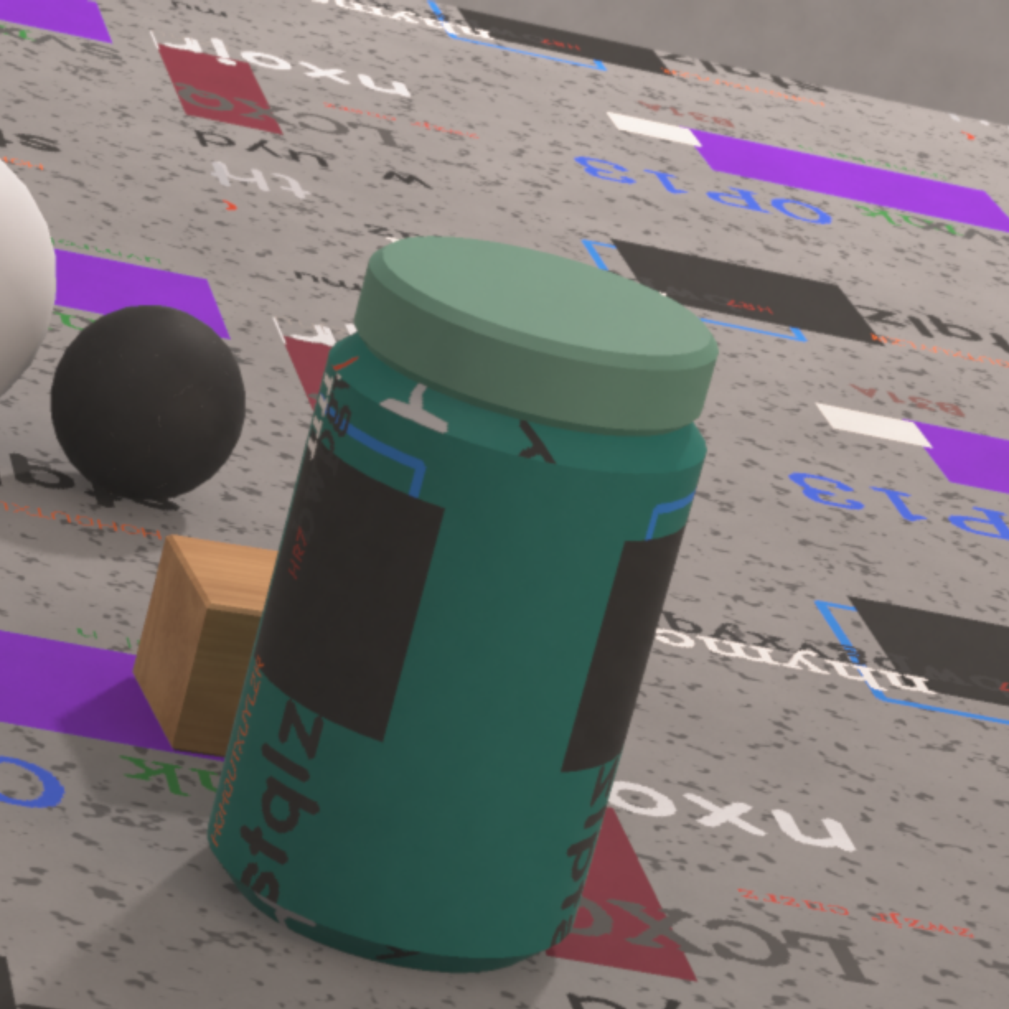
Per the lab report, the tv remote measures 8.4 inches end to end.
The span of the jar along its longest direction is 5.1 inches.
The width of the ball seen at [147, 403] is 1.6 inches.
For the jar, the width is 2.7 inches.
